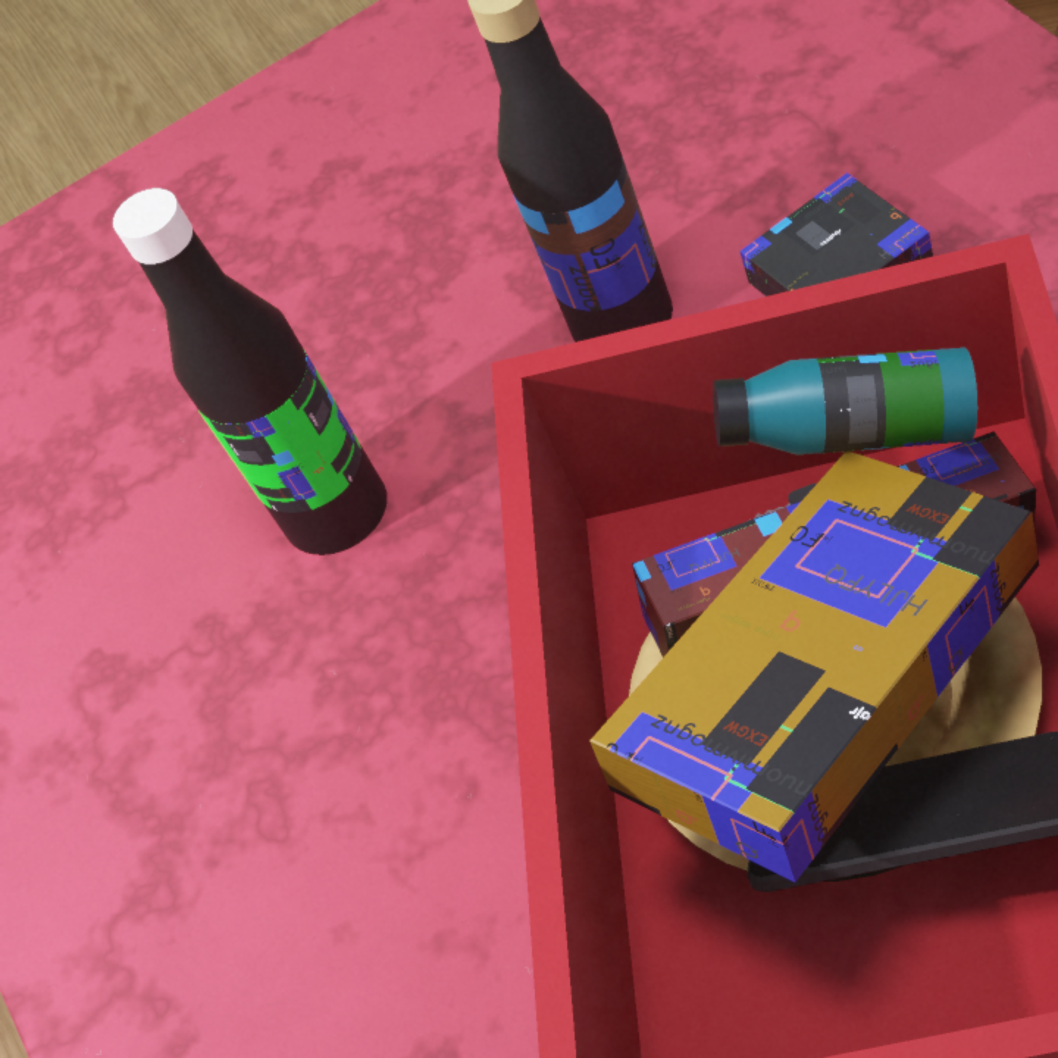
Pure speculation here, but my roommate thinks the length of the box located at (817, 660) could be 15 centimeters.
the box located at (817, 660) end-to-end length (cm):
19.1
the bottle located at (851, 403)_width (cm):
4.2
